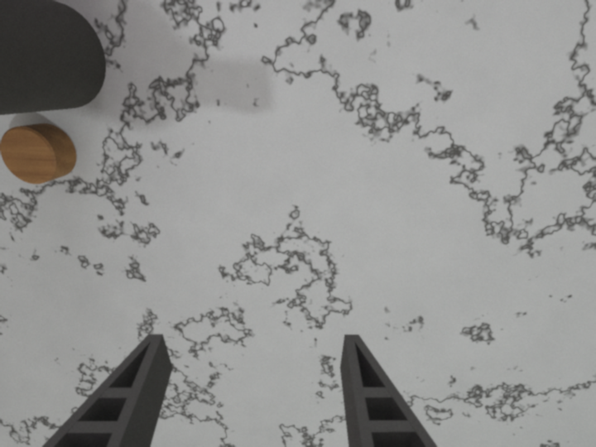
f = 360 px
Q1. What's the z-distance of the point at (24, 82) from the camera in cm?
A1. 19

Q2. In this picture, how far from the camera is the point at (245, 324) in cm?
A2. 32

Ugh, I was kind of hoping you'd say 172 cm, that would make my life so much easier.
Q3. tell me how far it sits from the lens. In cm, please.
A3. 32

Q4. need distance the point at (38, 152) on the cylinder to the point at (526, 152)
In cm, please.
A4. 34

